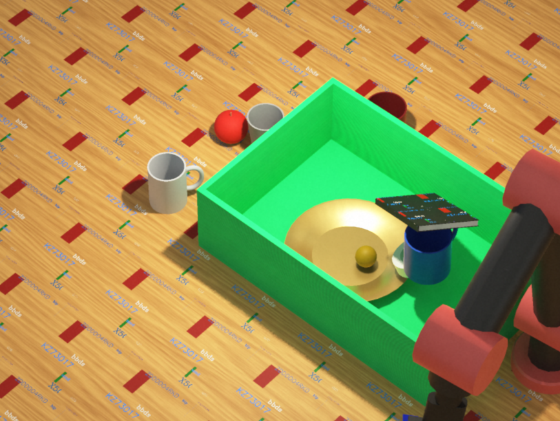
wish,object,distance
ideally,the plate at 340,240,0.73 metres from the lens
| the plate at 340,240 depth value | 4.21 metres. |
